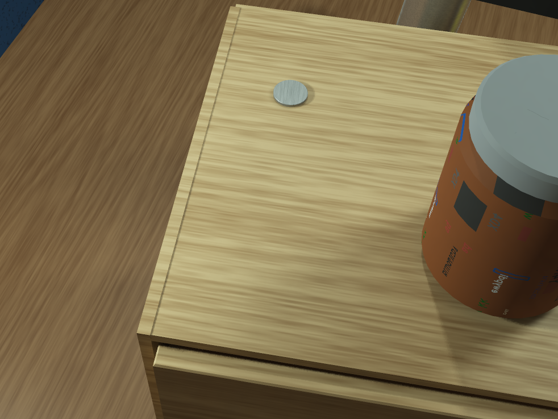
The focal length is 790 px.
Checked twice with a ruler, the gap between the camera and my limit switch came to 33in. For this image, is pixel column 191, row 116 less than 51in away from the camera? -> Yep
